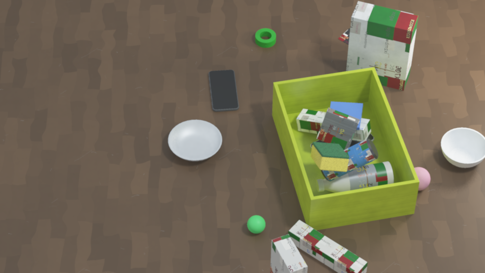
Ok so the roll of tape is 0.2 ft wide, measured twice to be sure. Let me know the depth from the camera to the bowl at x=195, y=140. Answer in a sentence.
The camera is 12.2 ft from the bowl at x=195, y=140.
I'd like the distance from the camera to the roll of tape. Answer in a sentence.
The camera is 13 ft from the roll of tape.
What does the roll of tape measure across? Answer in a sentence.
It's 0.2 ft, as stated.
